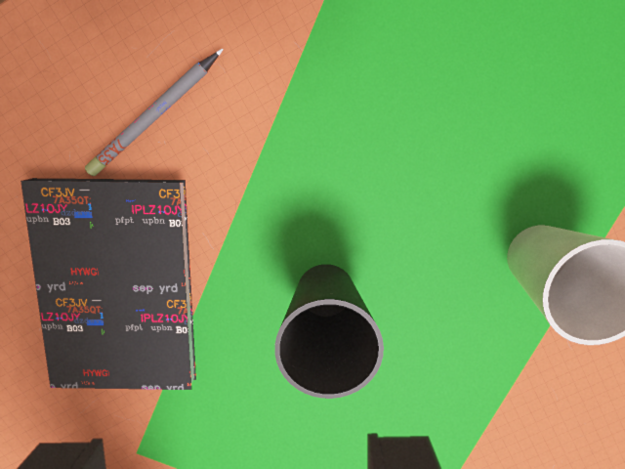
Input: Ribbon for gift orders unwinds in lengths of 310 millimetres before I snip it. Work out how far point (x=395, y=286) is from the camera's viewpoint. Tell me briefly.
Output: Around 384 millimetres.
